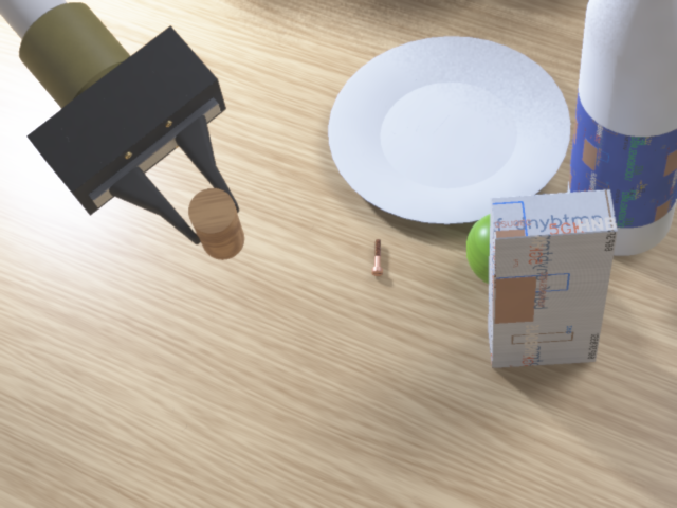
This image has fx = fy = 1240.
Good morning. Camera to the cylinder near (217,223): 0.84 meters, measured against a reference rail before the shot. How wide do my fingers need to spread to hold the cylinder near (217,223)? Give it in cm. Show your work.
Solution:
Distance from the camera = 84.0 cm (given)
Endpoints: (197, 233), (237, 214)
Apparent size = sqrt((237 - 197)^2 + (233 - 214)^2) = 44 px
Real size = distance from the camera * apparent size / focal length = 84.0 * 44 / 1240 = 3.0 cm
